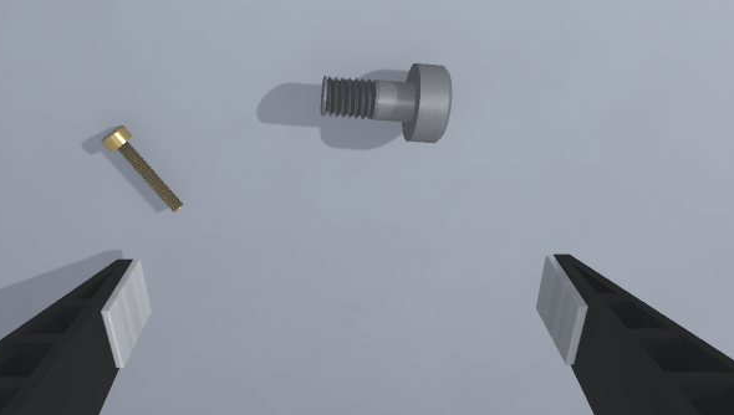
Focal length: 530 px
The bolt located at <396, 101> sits 20.1 centimetres from the camera.
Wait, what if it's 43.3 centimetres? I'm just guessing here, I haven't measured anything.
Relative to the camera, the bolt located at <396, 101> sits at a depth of 20.1 centimetres.
